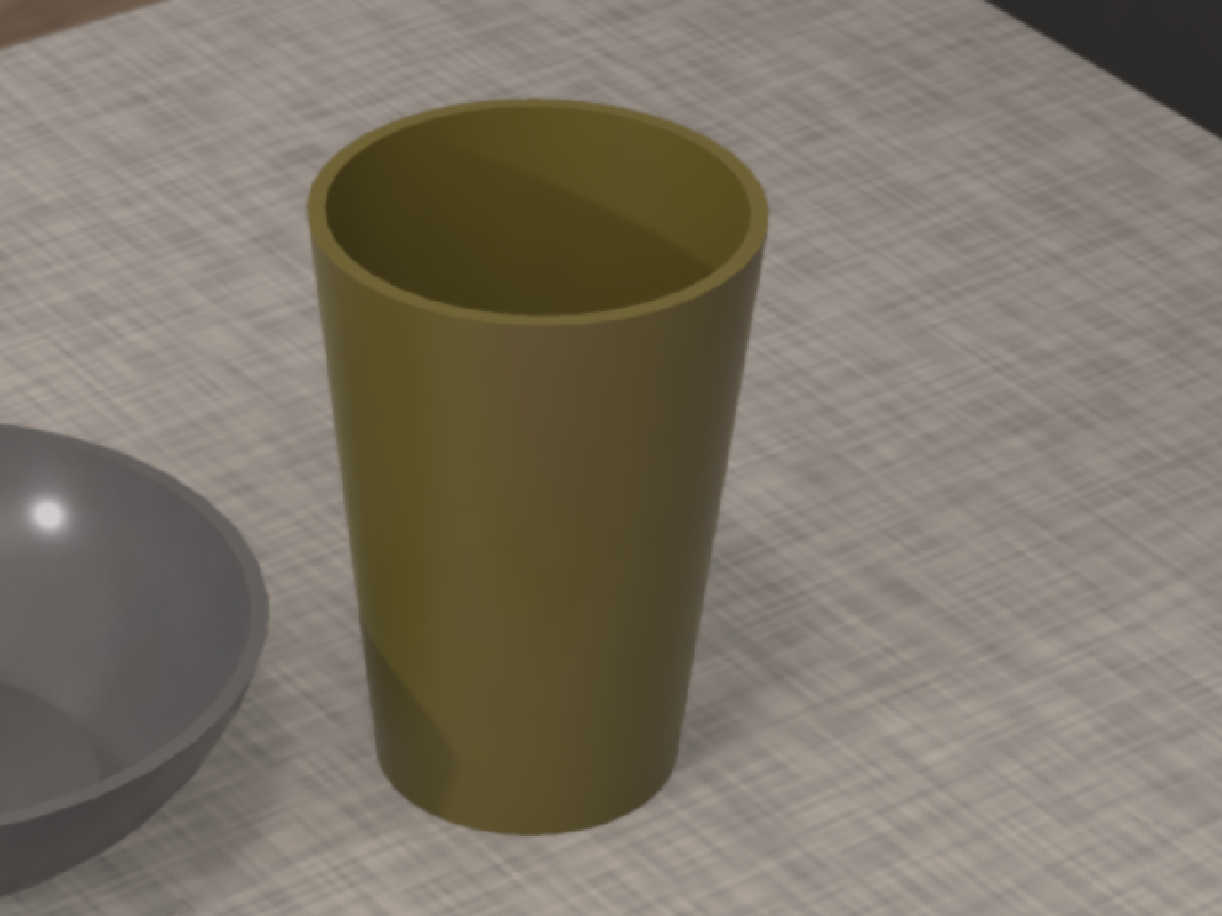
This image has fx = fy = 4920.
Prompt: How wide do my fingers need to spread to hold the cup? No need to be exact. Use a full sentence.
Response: Measured across, the cup comes to 6 cm.

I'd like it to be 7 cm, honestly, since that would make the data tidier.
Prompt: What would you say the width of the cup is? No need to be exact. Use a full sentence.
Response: For the cup, the width is 6 cm.

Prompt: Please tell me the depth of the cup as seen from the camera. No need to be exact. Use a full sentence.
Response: Relative to the camera, the cup sits at a depth of 79 cm.

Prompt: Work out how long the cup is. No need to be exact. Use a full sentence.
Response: The span of the cup along its longest direction is 12 cm.

